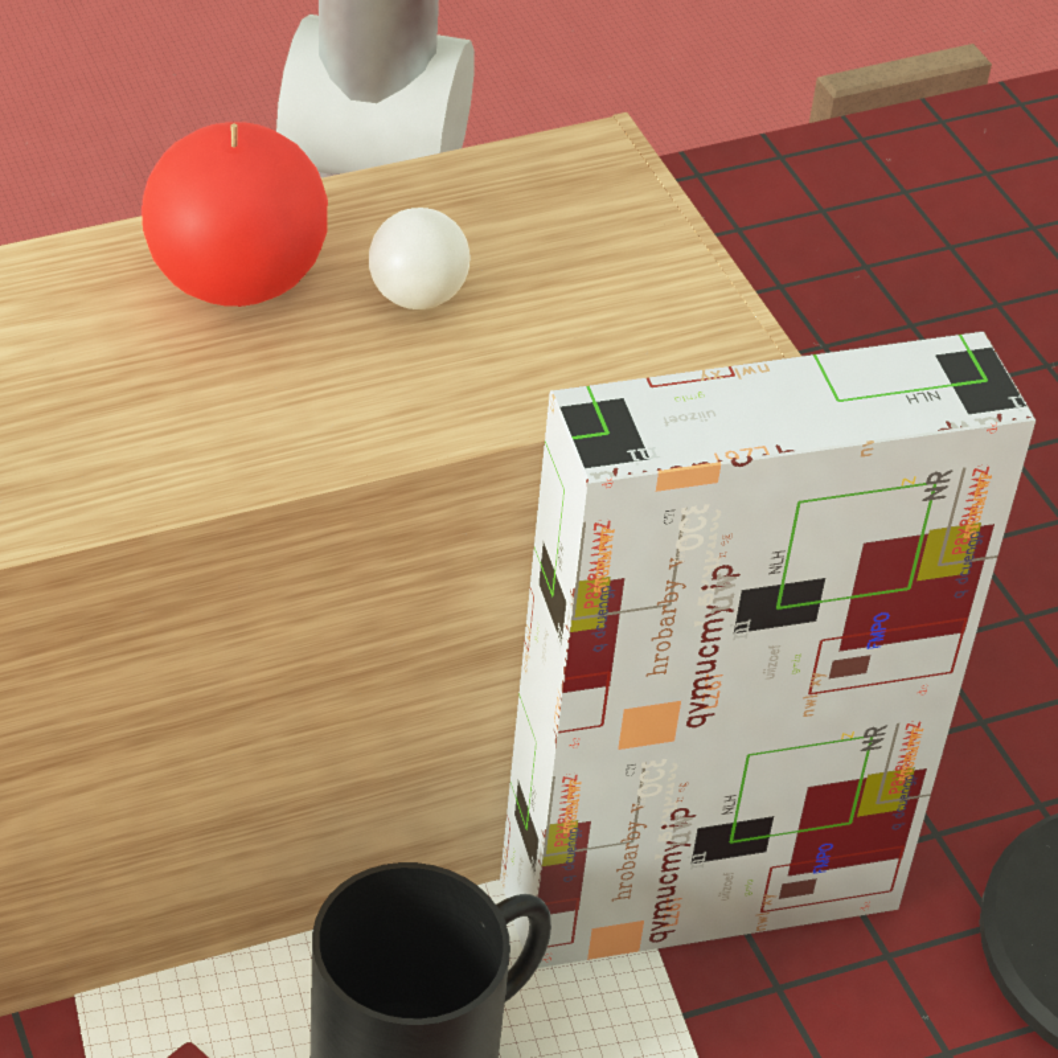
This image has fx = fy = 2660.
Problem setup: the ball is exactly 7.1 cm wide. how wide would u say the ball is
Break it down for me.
True size = 7.1 cm (given)
No estimate is needed, so the answer is 7.1 cm.
